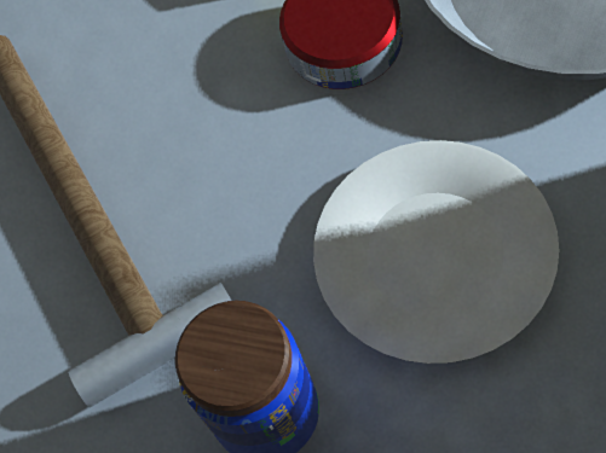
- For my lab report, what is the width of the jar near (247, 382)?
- The true width of the jar near (247, 382) is 6.4 cm.
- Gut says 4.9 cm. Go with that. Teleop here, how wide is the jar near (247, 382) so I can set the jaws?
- Width-wise, the jar near (247, 382) comes in at 6.4 cm.
